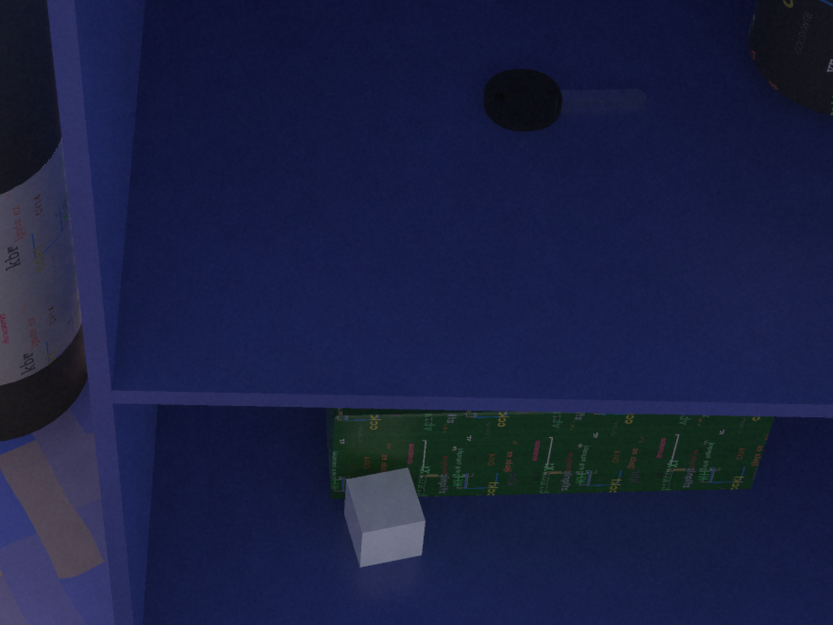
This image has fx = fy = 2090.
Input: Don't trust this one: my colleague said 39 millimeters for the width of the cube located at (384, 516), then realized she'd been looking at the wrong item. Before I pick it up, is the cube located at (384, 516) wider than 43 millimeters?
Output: no
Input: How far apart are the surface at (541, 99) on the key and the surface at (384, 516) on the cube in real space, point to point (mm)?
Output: 189 millimeters
